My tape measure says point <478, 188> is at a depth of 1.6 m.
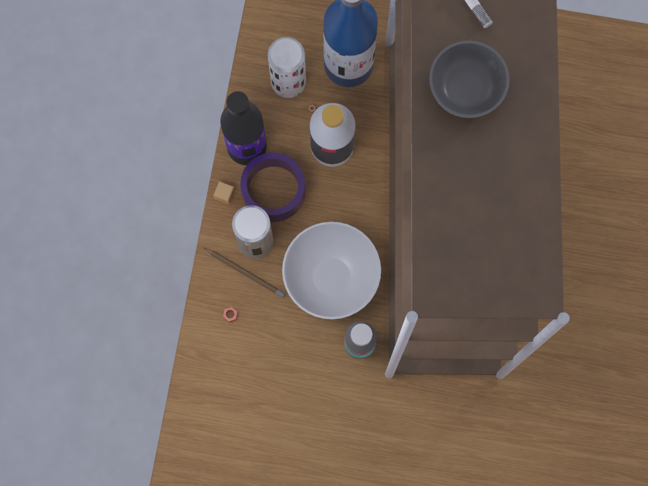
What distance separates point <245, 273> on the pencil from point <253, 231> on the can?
I get 0.13 m.
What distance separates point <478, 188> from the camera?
No need to estimate: it's 1.6 m.
